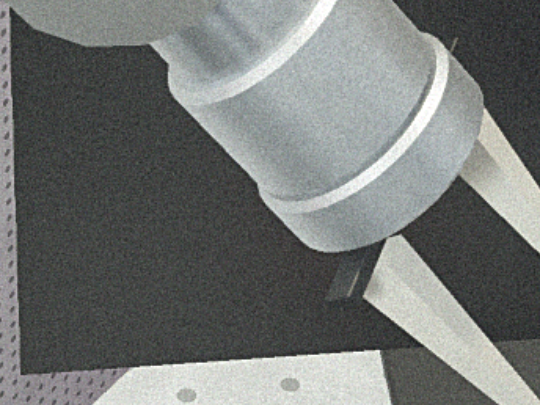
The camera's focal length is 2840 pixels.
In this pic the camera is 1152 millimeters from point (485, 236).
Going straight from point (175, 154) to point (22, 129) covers 61 millimeters.
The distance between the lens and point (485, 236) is 1152 millimeters.
